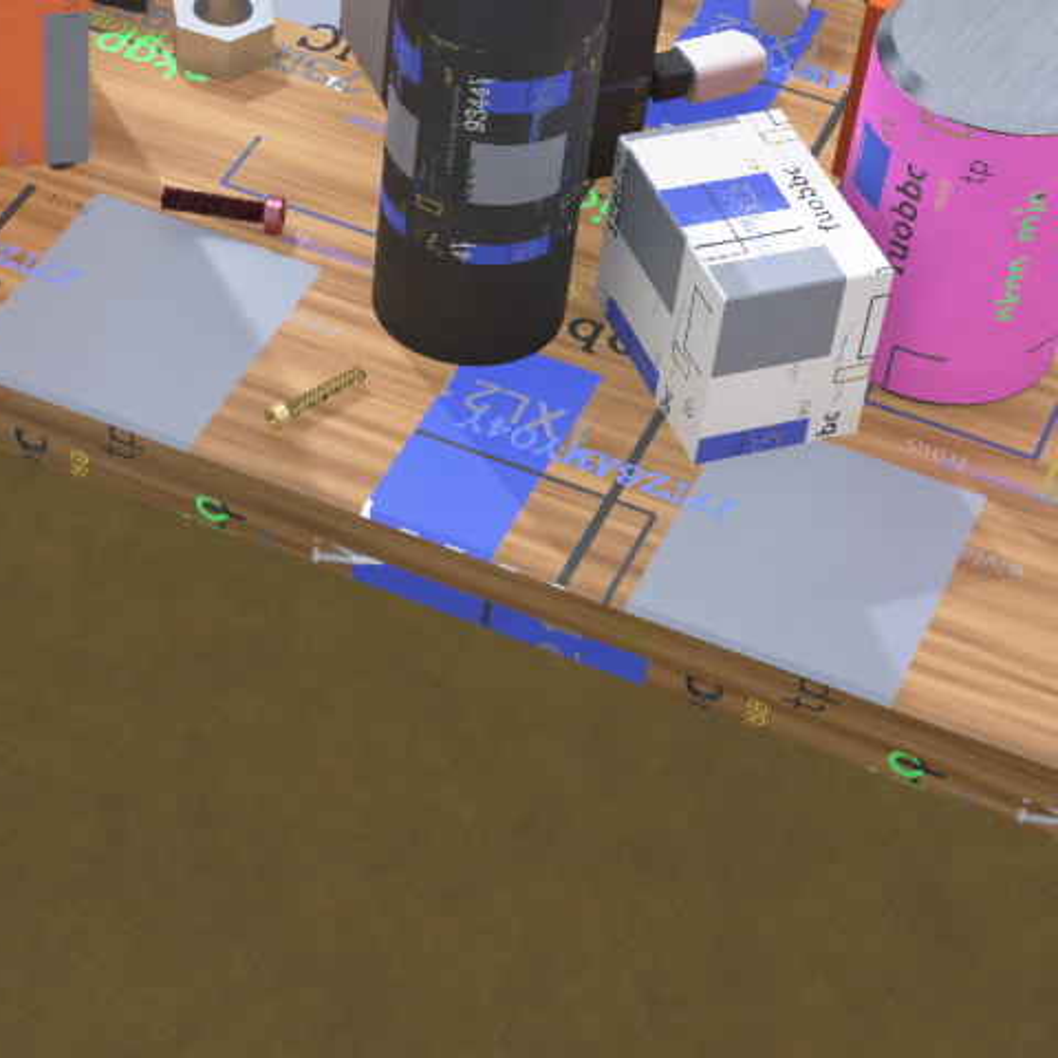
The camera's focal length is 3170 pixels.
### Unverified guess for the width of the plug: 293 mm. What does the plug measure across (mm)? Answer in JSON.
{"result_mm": 21}

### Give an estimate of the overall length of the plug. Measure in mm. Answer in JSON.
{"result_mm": 41}

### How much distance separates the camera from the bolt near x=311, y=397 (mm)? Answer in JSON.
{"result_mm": 933}

